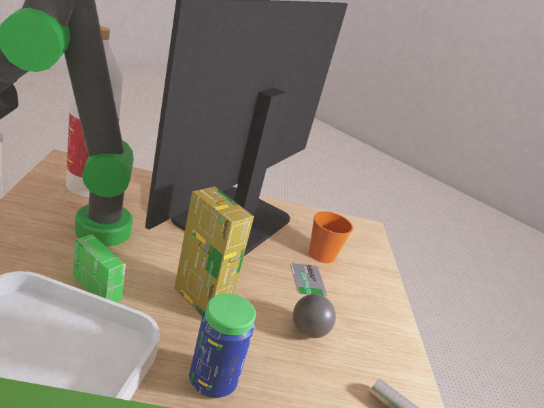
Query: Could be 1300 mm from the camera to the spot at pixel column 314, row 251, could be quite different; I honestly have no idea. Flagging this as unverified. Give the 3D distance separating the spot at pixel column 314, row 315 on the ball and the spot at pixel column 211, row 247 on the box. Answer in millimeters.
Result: 183 mm
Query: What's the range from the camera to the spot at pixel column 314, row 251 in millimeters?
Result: 949 mm
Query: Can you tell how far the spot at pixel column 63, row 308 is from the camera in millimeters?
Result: 695 mm
